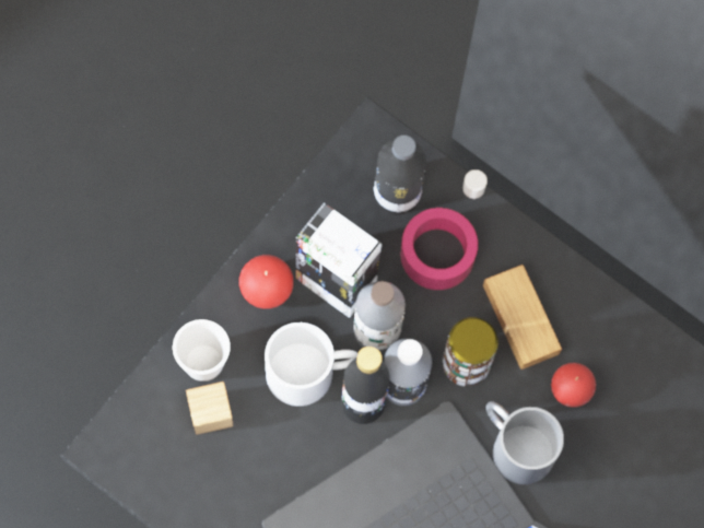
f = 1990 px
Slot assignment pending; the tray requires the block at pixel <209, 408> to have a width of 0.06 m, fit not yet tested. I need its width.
0.05 m or so.

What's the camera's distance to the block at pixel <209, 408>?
2.67 m from the camera.

